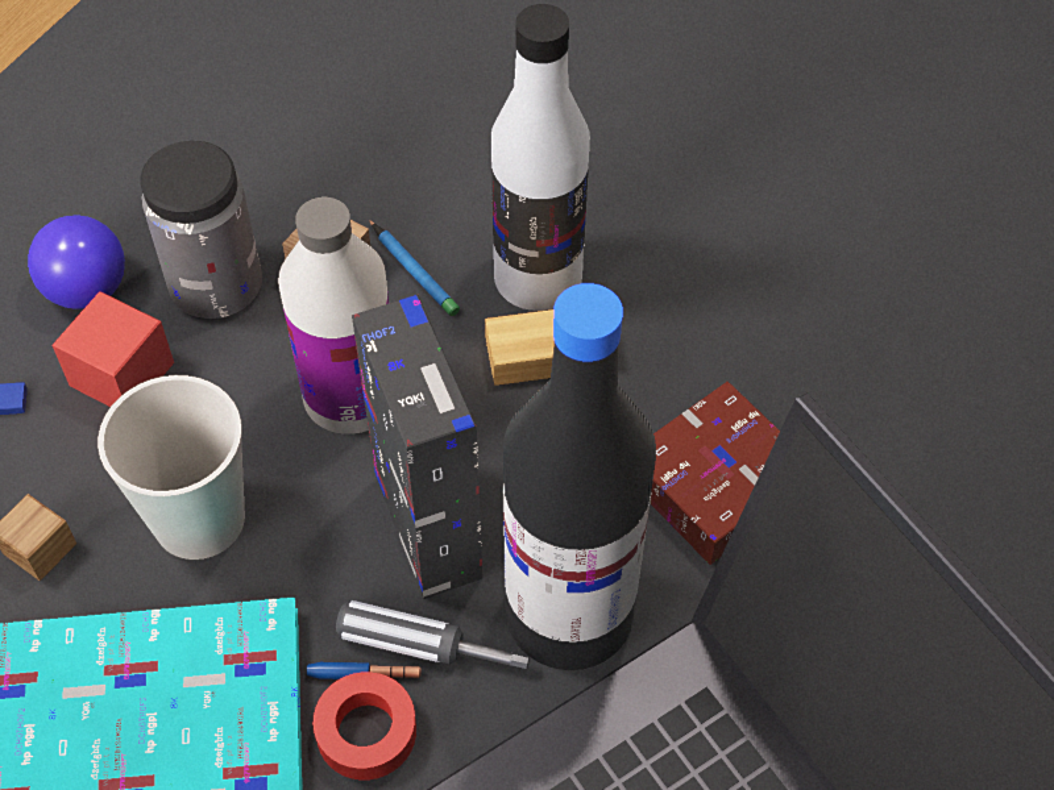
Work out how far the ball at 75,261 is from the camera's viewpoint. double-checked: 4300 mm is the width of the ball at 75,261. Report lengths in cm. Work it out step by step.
4300 mm can't be right, so I'll go by the picture.
Actual span ≈ 5.8 cm
Opposite edges: (35, 281), (117, 240)
Span in the image = √((117 - 35)² + (281 - 240)²) = 92 px
Focal length ≈ 1590 px
Distance = focal length · actual span / span in the image = 1590 · 5.8 / 92 = 100.2 cm
